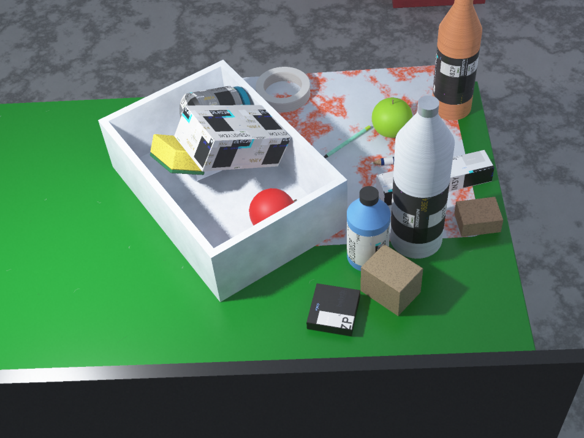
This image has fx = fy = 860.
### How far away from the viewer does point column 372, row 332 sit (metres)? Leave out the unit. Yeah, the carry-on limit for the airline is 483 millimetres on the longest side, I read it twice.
1.36

